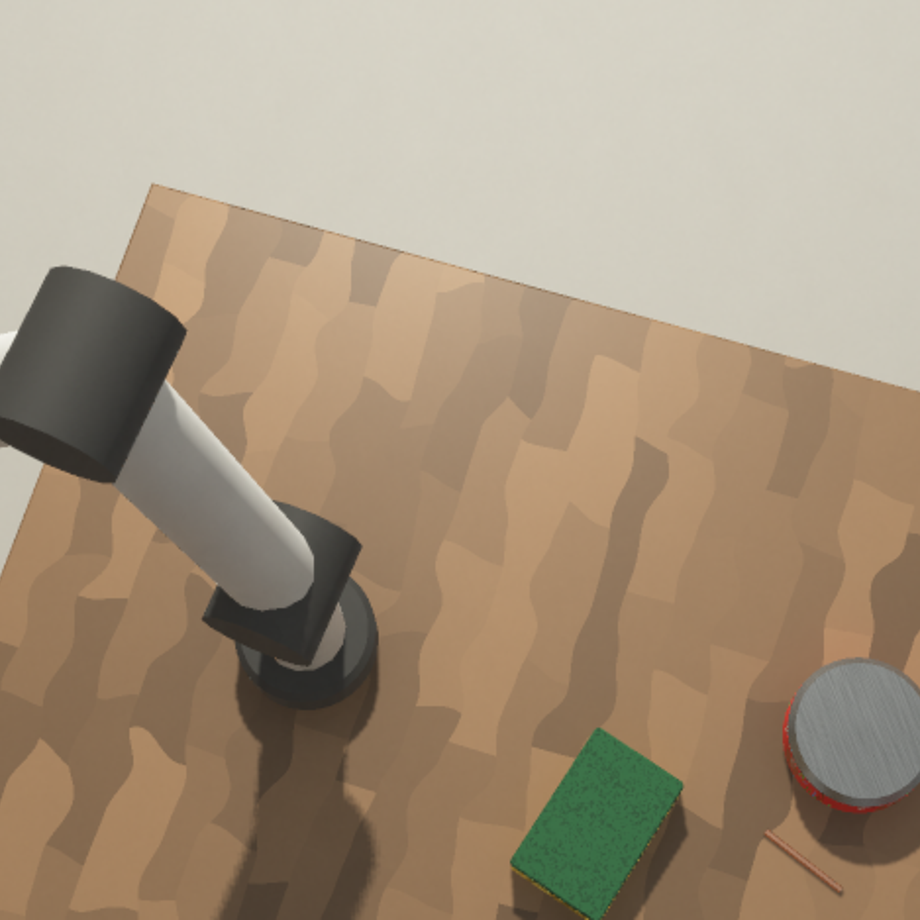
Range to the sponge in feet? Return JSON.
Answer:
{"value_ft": 4}
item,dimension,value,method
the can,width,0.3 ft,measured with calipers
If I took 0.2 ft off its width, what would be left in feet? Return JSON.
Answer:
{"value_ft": 0.1}
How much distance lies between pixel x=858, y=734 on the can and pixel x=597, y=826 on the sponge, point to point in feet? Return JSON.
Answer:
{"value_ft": 0.6}
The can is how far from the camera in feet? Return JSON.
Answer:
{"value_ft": 4.3}
